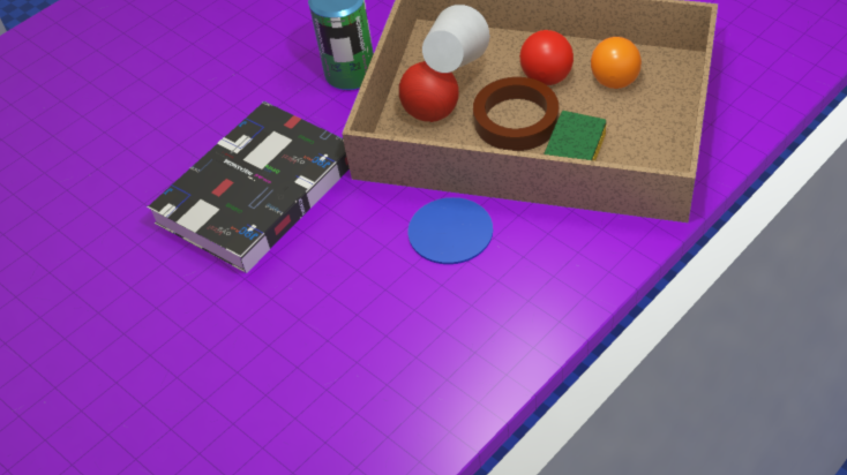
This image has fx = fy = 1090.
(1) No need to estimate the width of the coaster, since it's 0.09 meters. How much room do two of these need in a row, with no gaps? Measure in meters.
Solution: 0.18 meters.
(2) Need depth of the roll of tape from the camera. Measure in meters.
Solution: Approx. 1.29 meters.
